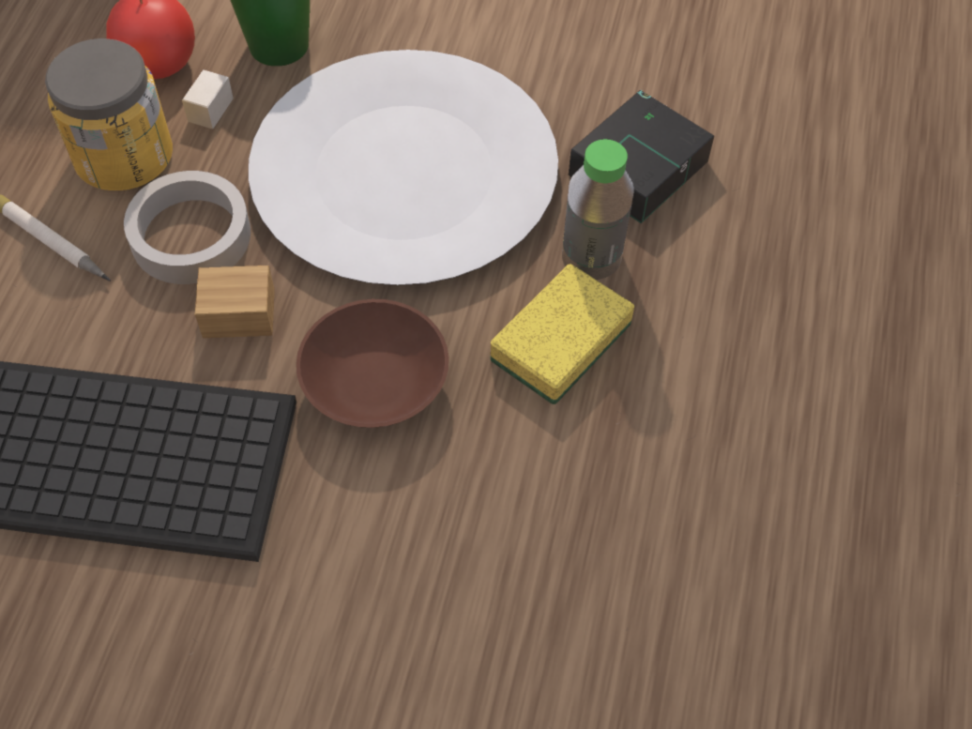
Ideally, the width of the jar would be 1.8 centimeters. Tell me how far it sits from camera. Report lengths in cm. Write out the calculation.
True size ~ 8.1 cm
Edges: (59, 129), (158, 99)
Size in the image = sqrt((158 - 59)**2 + (129 - 99)**2) = 103 px
Focal length ~ 1210 px
Distance from the camera = focal length * true size / size in the image = 1210 * 8.1 / 103 = 95.2 cm
